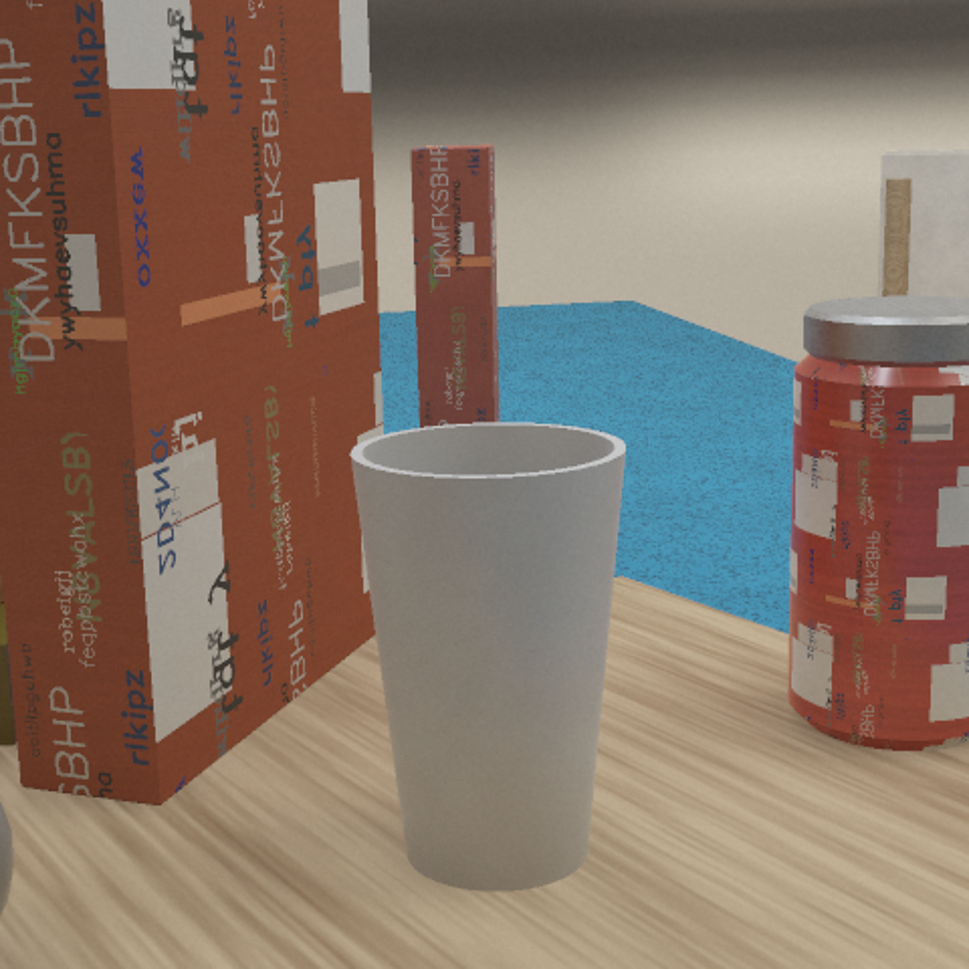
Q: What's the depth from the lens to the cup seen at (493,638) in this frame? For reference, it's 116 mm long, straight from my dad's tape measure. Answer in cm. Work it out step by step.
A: Physical size = 11.6 cm (given)
Edge pixels: (488, 422), (488, 891)
Size in pixels = 891 − 422 = 469 px
Focal length ≈ 1600 px
Distance from the camera = focal length × physical size ÷ size in pixels = 1600 × 11.6 ÷ 469 = 39.6 cm
